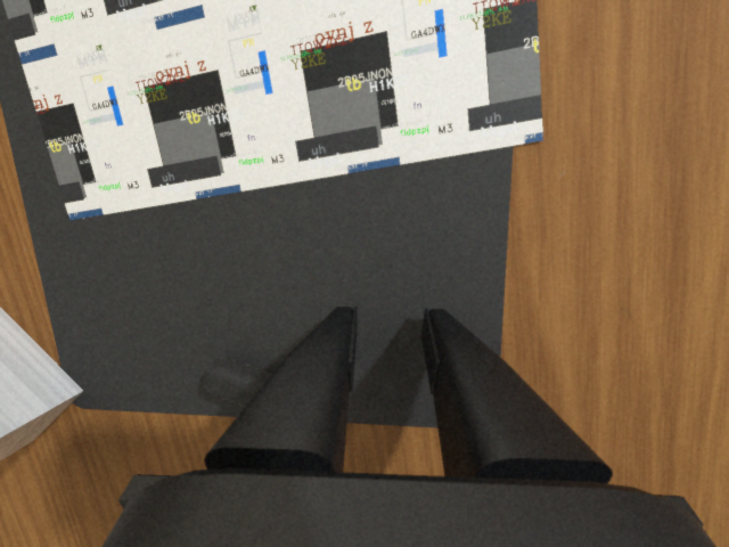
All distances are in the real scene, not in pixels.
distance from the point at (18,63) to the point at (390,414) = 22.7 centimetres
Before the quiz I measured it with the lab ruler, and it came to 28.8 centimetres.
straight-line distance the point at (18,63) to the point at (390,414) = 28.8 centimetres
